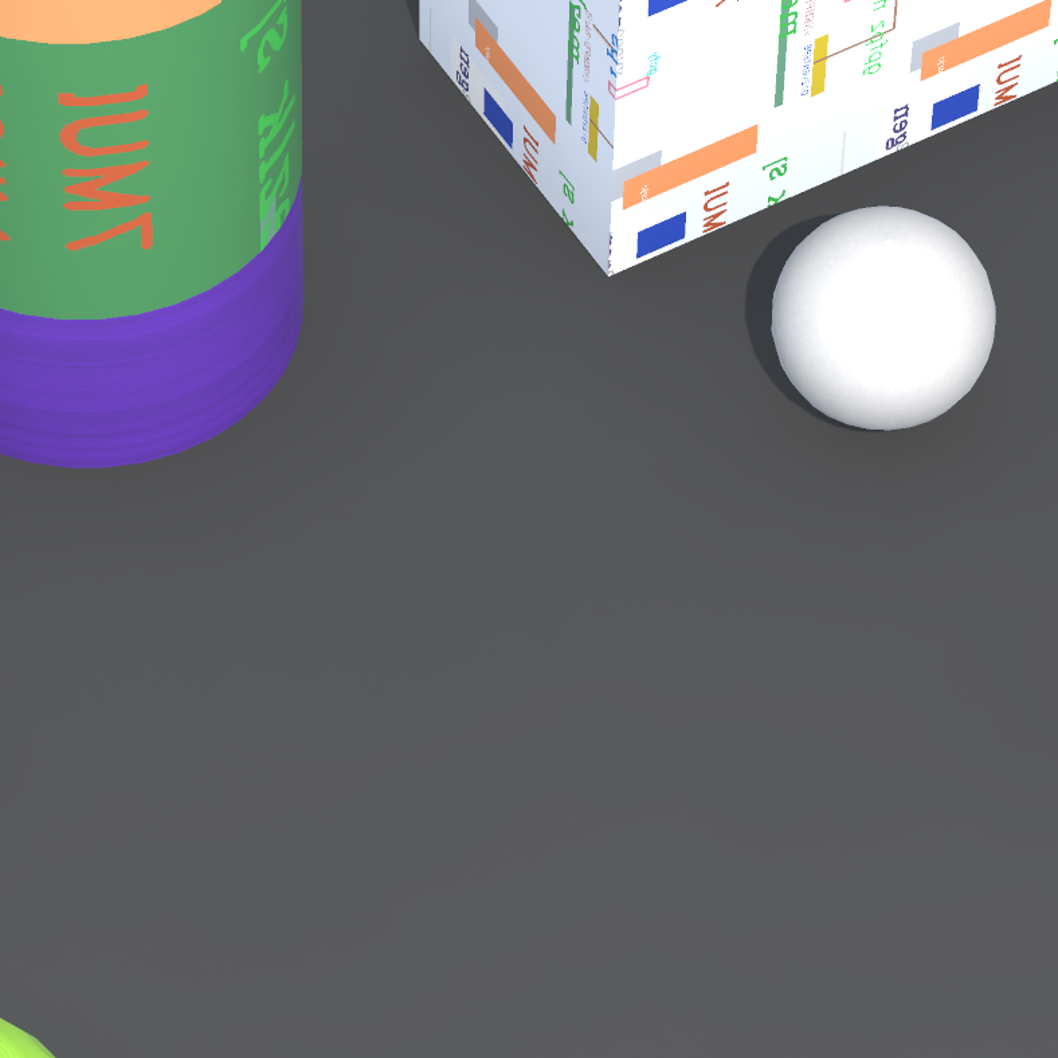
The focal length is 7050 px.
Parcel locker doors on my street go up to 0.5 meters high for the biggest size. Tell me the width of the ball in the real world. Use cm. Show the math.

Distance from the camera ~ 124.2 cm
Endpoints: (772, 317), (994, 317)
Span in the image = 994 - 772 = 222 px
True span = distance from the camera * span in the image / focal length = 124.2 * 222 / 7050 = 3.9 cm
